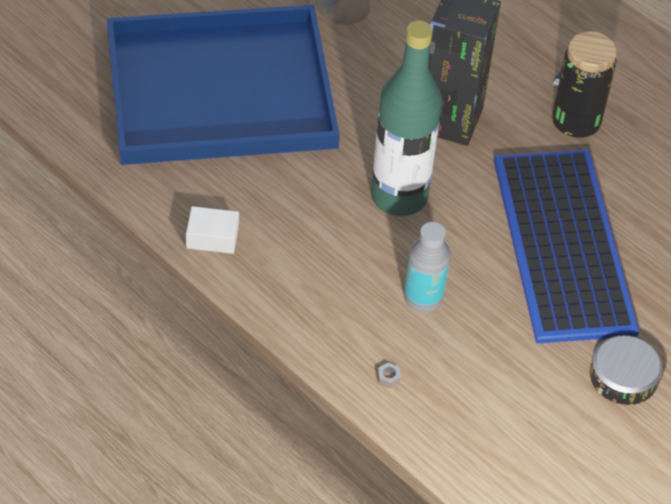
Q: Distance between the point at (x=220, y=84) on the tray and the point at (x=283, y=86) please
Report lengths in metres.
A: 0.09m.
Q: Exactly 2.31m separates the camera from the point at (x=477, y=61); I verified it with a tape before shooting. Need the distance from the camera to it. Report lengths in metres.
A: 2.31m.
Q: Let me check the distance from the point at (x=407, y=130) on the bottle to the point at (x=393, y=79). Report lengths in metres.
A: 0.06m.
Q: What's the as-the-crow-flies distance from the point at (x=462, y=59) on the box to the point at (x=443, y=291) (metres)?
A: 0.3m.
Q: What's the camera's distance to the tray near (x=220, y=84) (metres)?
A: 2.48m.
